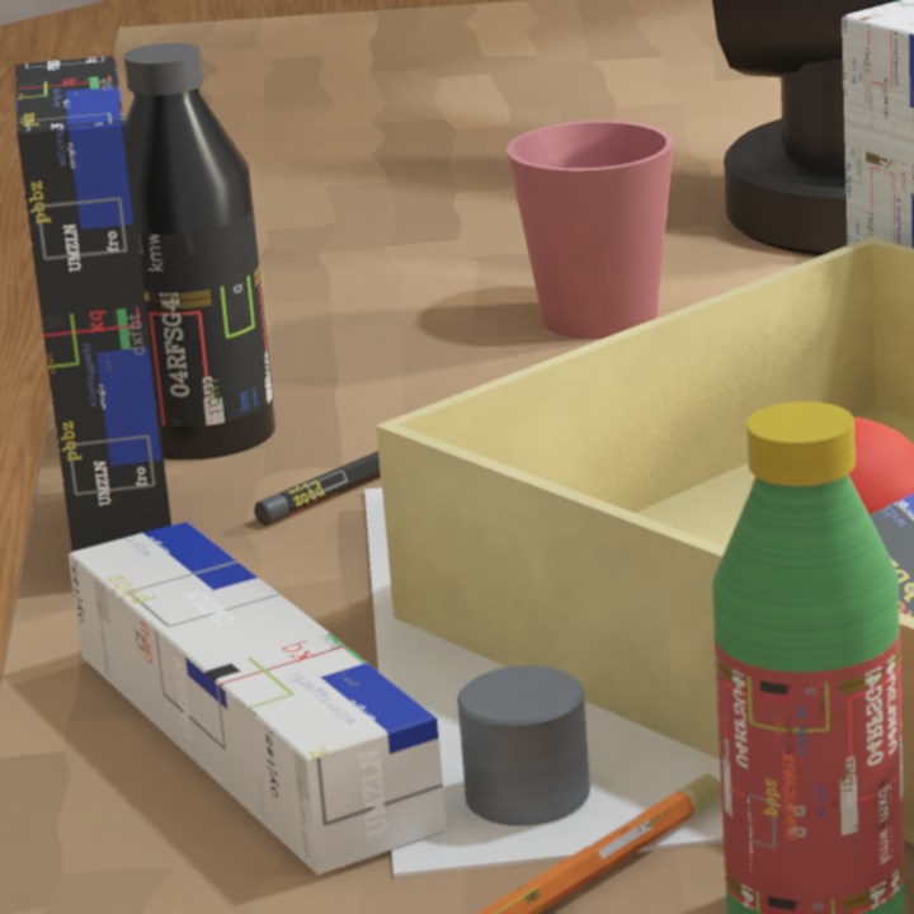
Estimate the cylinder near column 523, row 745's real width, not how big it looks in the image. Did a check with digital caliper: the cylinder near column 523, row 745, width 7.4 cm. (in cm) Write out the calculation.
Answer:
Actual span ≈ 7.4 cm (given)
There's nothing to calculate: the width is 7.4 cm.
